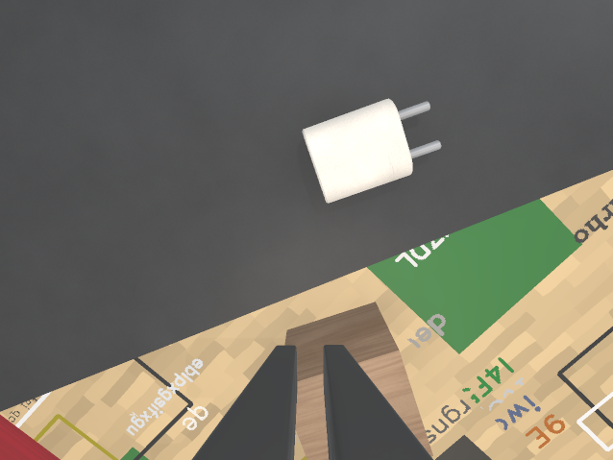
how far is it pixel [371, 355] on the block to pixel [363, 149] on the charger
9 cm
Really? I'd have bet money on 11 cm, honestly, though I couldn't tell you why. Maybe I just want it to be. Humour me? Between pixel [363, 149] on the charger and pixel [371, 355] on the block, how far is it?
9 cm
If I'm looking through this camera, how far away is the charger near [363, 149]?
15.8 cm
